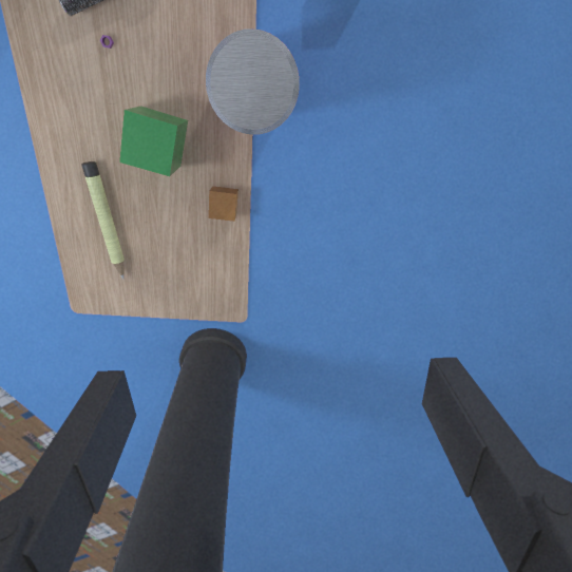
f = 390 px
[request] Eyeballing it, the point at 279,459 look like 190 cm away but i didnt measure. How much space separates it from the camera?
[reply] 64.7 cm.
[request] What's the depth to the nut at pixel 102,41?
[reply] 35.7 cm.
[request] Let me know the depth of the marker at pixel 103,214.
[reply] 42.4 cm.
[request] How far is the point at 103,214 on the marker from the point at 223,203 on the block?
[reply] 13.4 cm.
